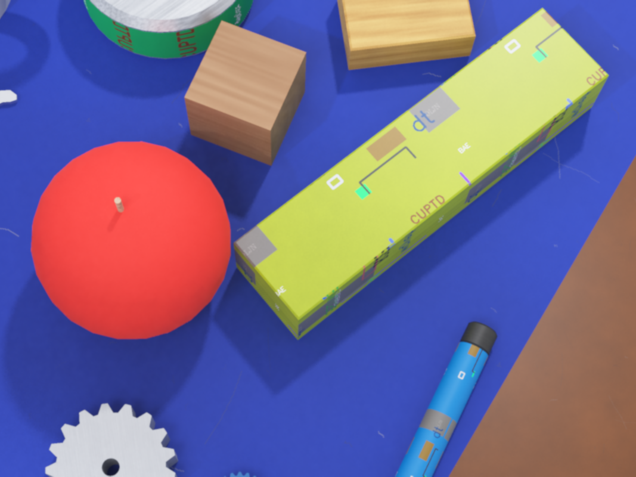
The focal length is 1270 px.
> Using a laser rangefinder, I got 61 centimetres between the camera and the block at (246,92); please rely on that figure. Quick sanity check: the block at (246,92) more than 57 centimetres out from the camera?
Yes.
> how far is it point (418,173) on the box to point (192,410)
16 centimetres.
